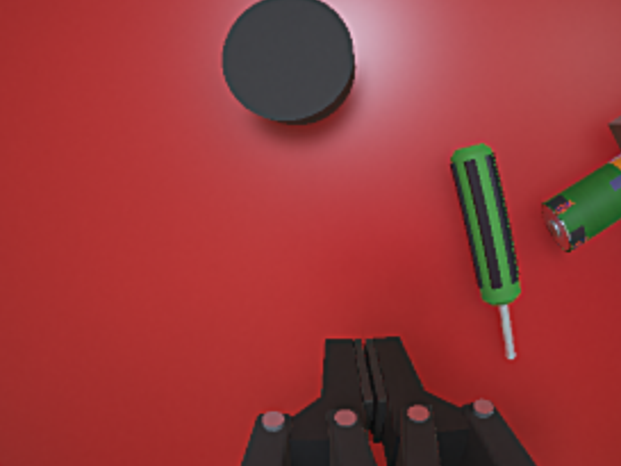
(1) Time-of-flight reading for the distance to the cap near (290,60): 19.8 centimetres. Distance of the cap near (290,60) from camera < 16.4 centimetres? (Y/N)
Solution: N
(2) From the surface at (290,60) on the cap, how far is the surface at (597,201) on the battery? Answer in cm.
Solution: 17.3 centimetres
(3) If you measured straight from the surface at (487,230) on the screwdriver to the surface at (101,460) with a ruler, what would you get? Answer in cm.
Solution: 34 centimetres
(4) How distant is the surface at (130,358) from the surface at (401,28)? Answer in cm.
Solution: 27.2 centimetres
